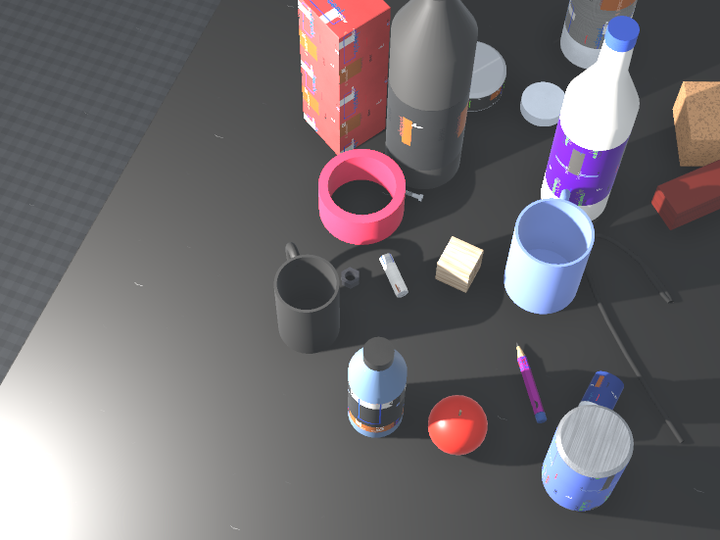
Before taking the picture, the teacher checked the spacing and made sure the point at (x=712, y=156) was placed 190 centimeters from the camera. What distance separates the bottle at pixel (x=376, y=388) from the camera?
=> 159 centimeters.
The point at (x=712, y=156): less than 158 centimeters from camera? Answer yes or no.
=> No
